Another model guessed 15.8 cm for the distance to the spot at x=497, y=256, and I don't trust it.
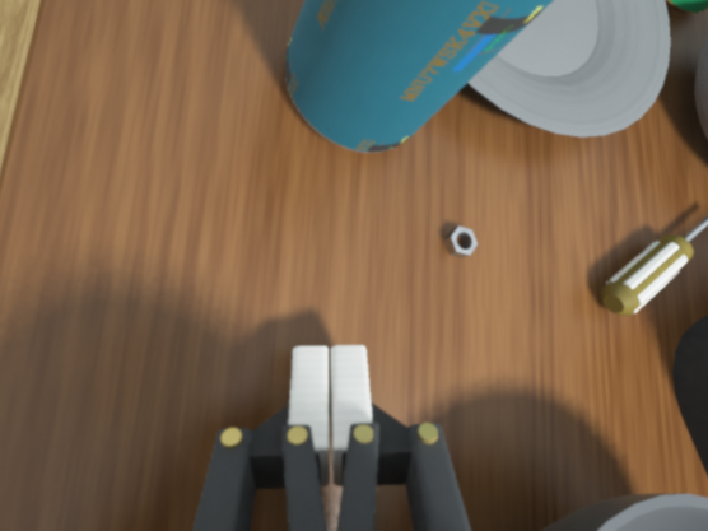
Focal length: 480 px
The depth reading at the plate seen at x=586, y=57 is 21.7 cm.
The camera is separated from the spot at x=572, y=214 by 20 cm.
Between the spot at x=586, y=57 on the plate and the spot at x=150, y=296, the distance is 20.7 cm.
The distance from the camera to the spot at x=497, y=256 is 18.1 cm.
